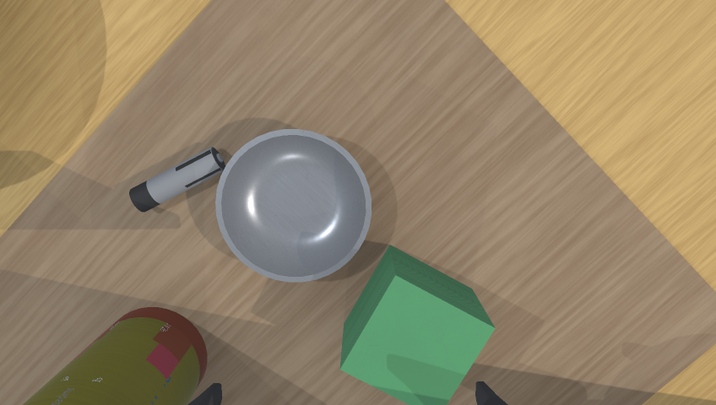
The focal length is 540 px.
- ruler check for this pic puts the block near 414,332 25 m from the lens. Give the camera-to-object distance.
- About 25 cm, going by the photo. Is 25 m a typo?
